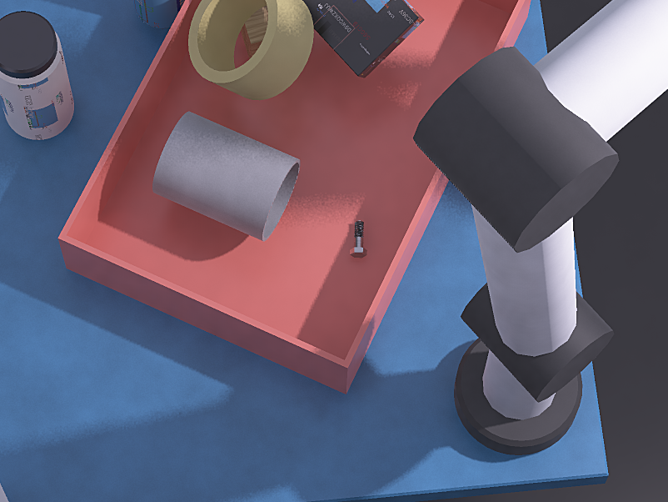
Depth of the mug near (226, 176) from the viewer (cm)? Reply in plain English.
Approximately 195 centimetres.
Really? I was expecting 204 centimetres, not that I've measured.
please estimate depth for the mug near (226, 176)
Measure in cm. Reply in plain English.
Depth: 195 centimetres.
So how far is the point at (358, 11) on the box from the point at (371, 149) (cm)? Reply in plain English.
Somewhere around 13 centimetres.
